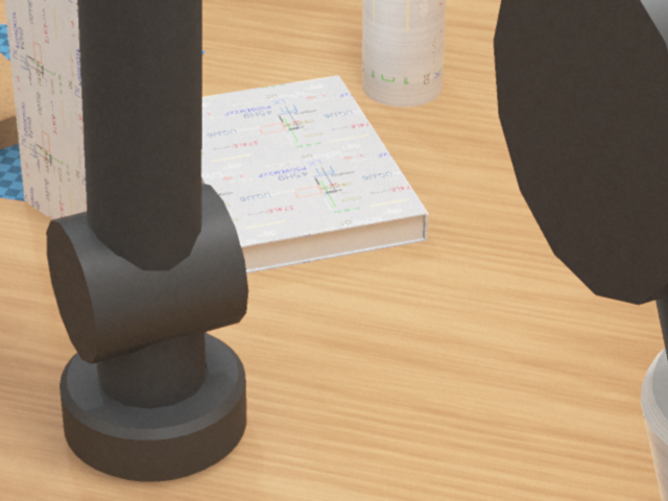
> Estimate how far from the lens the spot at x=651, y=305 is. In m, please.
1.16m
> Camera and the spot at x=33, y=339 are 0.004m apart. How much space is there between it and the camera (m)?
That 0.004m doesn't fit this picture. I'd estimate 1.13m.
